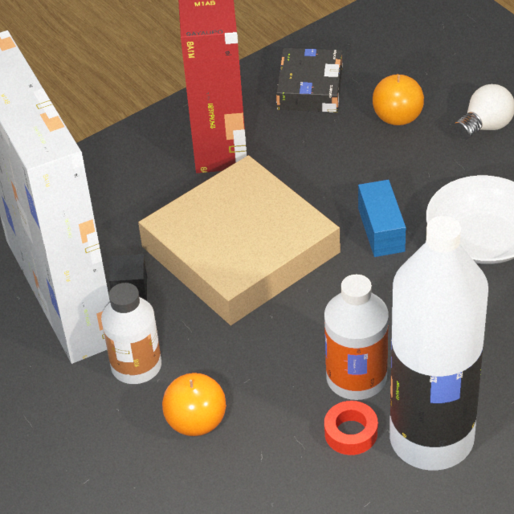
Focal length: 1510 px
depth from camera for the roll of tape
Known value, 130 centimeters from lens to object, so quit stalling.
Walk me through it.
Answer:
Depth: about 130.0 cm (as stated)
There's nothing to calculate: the depth is 130.0 cm.
